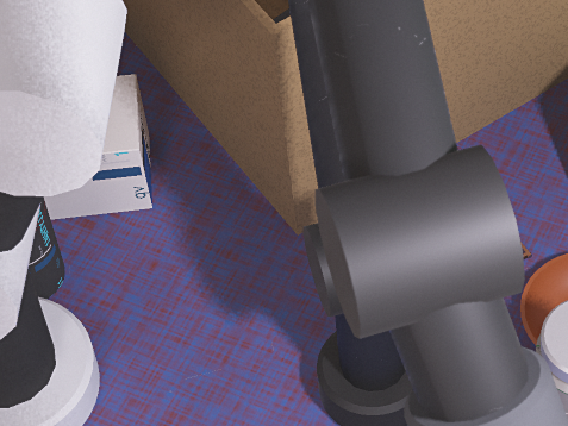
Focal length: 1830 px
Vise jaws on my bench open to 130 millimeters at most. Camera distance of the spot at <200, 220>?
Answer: 1371 millimeters
